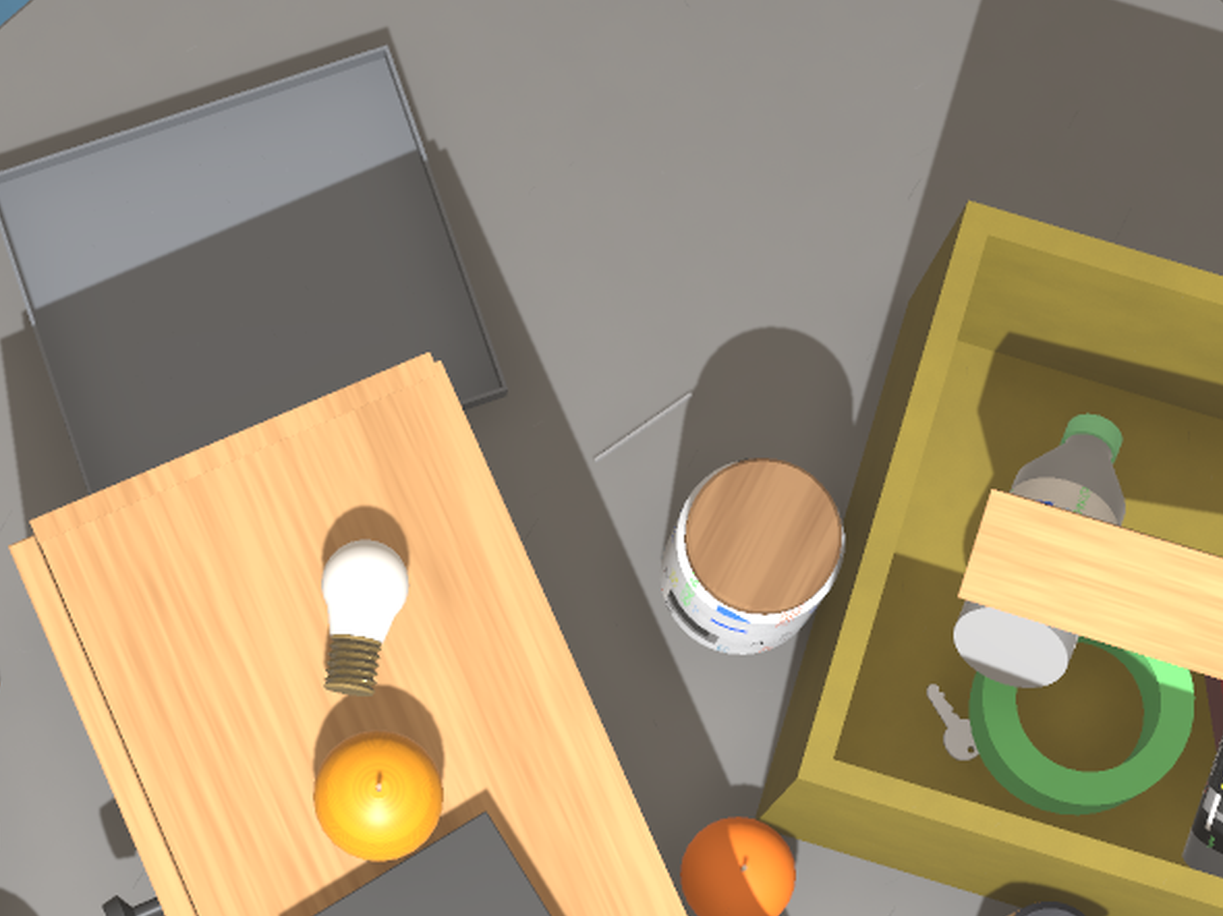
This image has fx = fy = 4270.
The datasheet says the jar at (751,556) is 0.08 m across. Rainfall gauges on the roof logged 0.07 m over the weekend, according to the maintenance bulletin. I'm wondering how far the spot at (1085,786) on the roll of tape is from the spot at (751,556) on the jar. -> roughly 0.21 m
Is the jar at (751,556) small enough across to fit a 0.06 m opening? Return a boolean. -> false
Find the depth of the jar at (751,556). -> roughly 2.07 m
